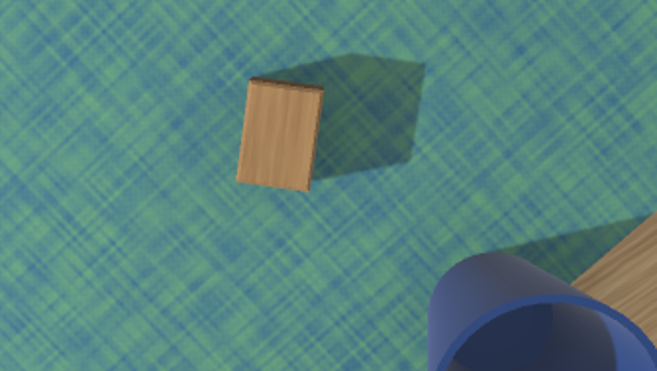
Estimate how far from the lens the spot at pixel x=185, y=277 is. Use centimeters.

45.5

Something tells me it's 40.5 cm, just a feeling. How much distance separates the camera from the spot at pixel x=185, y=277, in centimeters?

45.5

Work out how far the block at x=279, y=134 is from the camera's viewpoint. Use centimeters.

41.7

